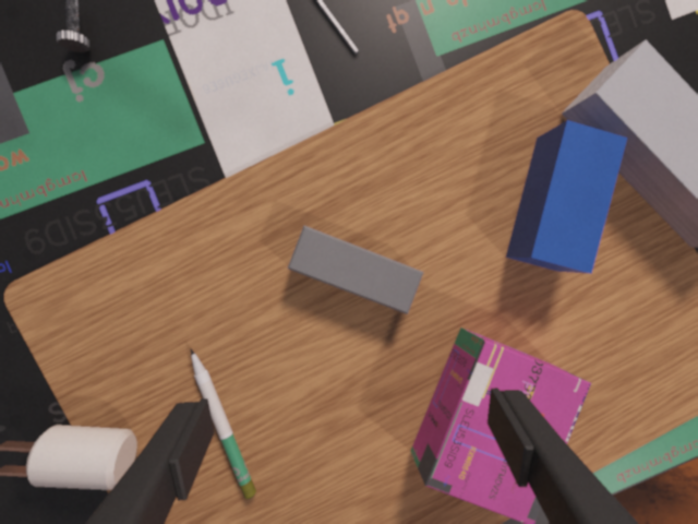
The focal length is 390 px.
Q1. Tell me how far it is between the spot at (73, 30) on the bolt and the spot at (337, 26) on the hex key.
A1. approx. 0.142 metres

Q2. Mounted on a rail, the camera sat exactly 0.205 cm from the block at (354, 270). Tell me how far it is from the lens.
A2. I think there's been a mix-up: it looks like 0.205 metres, not 0.205 cm.

